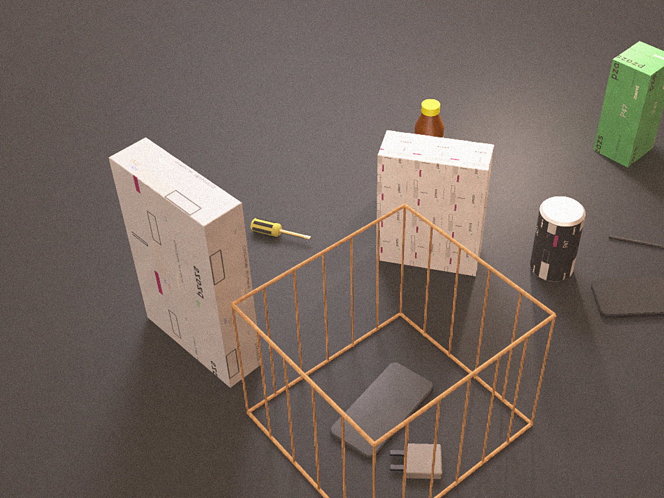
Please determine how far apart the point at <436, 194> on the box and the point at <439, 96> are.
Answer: 49.8 cm
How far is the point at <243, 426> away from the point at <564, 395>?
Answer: 43.6 cm
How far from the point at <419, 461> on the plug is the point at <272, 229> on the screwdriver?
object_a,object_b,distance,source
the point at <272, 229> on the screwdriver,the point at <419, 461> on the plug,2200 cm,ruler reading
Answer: About 48.3 cm, going by the photo. Is 2200 cm a typo?
